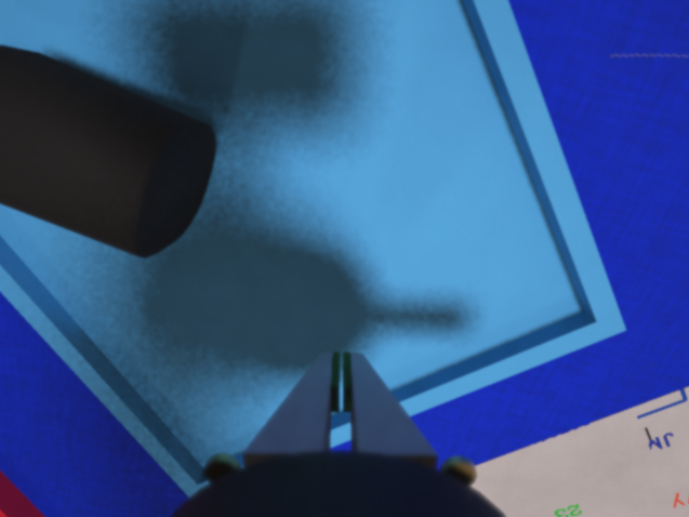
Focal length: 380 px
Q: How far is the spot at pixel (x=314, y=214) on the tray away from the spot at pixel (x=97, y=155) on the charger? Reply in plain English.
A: A straight line from the spot at pixel (x=314, y=214) on the tray to the spot at pixel (x=97, y=155) on the charger would be 0.064 meters long.
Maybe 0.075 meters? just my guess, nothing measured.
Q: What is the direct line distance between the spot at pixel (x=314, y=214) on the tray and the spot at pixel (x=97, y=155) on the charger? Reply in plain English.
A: A string stretched from the spot at pixel (x=314, y=214) on the tray to the spot at pixel (x=97, y=155) on the charger would measure 0.064 meters.
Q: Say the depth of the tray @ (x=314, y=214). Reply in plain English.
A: The camera sees the tray @ (x=314, y=214) at a depth of 0.13 meters.
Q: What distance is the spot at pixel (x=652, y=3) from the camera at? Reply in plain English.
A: The camera sees the spot at pixel (x=652, y=3) at a depth of 0.108 meters.
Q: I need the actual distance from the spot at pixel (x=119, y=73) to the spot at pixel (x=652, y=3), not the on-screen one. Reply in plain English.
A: The 3D distance between the spot at pixel (x=119, y=73) and the spot at pixel (x=652, y=3) comes to 0.157 meters.
